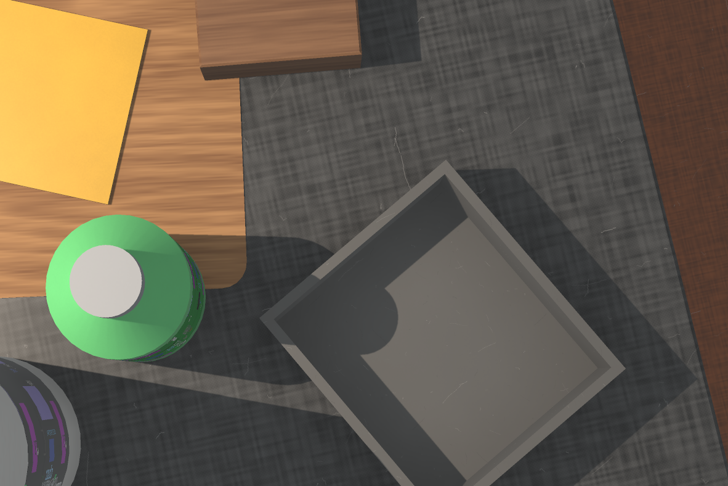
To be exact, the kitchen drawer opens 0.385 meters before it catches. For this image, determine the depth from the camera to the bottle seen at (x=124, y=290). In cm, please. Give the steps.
Actual size ~ 6.3 cm
Opposite edges: (72, 343), (174, 241)
Size in the image = sqrt((174 - 72)**2 + (343 - 241)**2) = 144 px
Focal length ~ 1760 px
Depth = focal length * actual size / size in the image = 1760 * 6.3 / 144 = 77.0 cm
